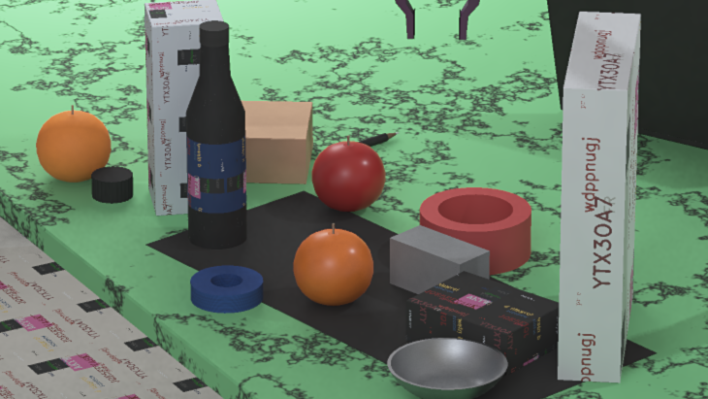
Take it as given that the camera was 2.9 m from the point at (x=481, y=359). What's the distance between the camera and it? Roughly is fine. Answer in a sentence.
Along the camera's viewing axis, the point at (x=481, y=359) is 2.9 m out.
